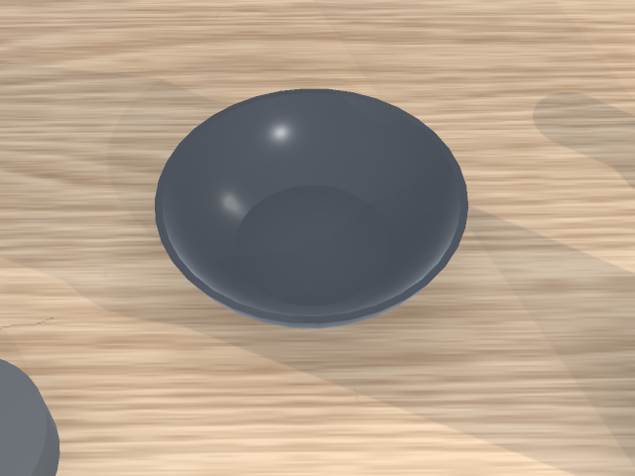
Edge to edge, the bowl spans 12 centimetres.
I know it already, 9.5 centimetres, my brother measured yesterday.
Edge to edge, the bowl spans 9.5 centimetres.
